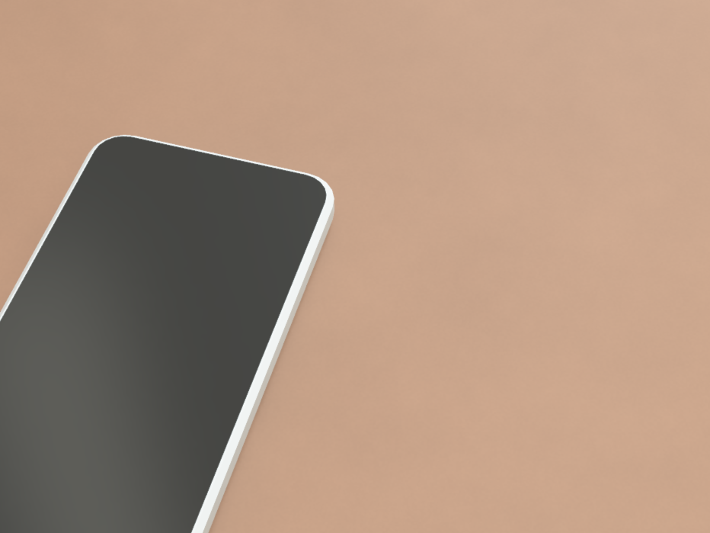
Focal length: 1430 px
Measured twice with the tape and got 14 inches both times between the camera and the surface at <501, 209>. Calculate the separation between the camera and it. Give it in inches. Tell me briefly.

The stated value is 14 inches.

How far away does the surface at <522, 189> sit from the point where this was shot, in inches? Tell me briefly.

14.2 inches.

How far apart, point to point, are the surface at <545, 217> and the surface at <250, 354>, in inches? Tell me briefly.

I get 3.3 inches.

